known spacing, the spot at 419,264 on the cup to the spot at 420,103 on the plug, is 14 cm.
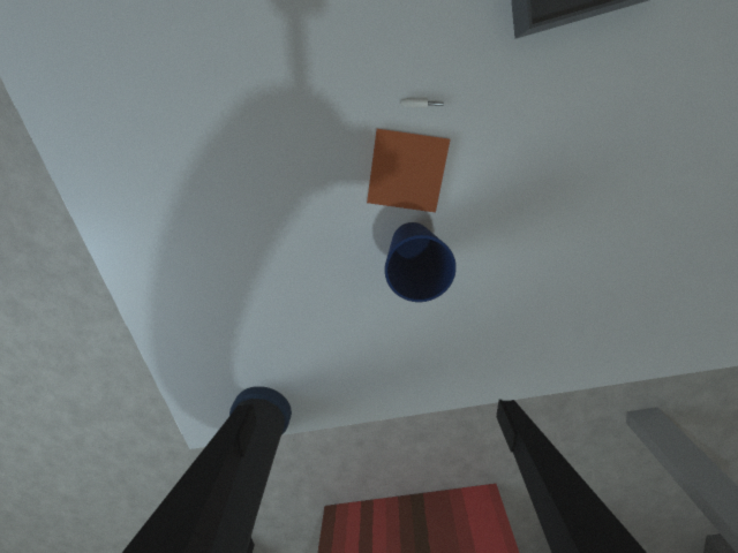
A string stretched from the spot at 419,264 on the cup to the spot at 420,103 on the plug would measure 14 cm.
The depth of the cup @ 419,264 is 35 cm.
